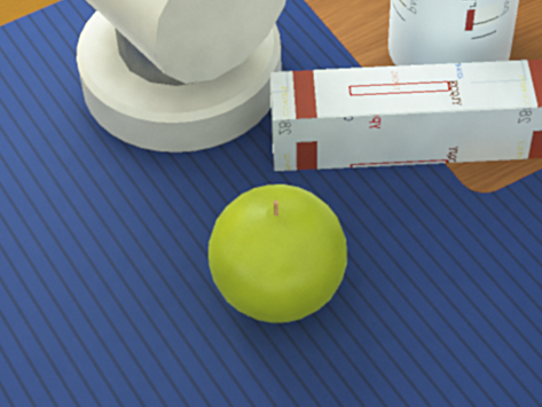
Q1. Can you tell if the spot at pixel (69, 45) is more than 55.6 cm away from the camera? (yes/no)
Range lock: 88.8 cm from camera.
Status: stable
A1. Yes

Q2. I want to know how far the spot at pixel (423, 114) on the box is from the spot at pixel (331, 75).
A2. Around 6.2 cm

